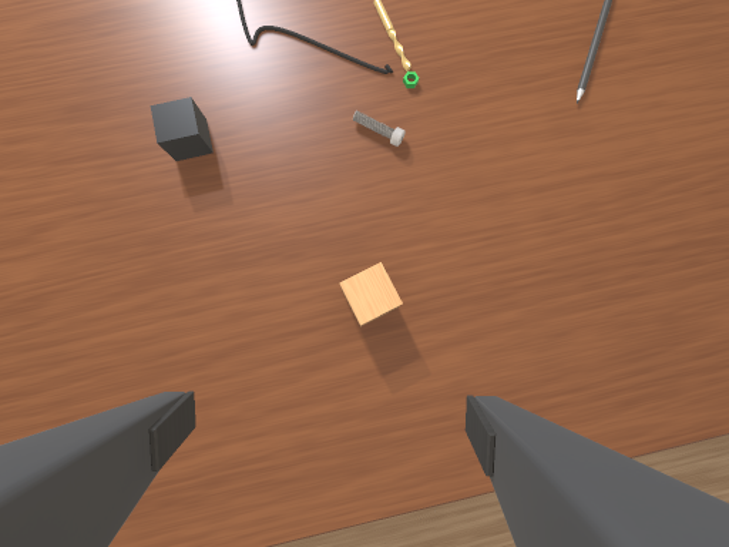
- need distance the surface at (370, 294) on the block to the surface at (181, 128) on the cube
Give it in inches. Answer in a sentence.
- Going straight from the surface at (370, 294) on the block to the surface at (181, 128) on the cube covers 8.4 in.
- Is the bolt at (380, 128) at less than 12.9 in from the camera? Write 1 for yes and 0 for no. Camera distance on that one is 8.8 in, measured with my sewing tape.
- 1
